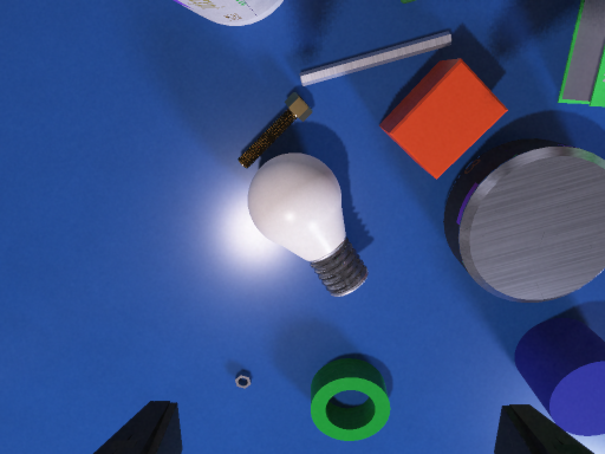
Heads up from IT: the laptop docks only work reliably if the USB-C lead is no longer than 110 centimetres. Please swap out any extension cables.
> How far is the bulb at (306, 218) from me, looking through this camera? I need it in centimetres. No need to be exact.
20
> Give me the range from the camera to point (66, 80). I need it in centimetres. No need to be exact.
23
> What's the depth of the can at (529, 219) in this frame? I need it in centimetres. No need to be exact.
21
